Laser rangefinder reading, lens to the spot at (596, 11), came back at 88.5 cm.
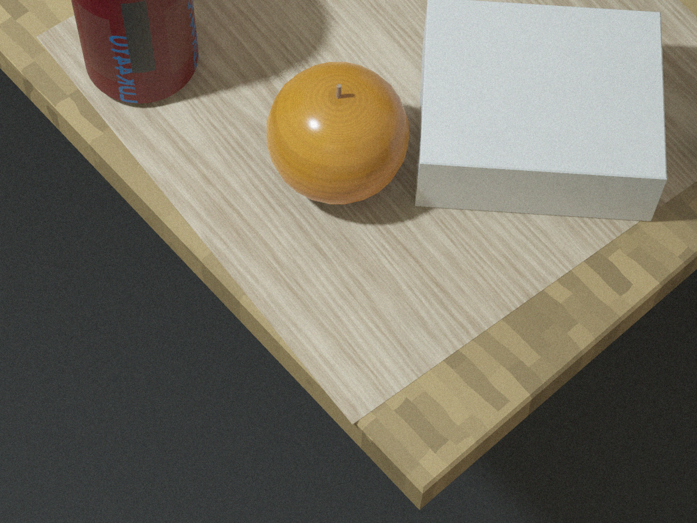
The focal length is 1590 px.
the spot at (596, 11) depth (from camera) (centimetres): 88.5
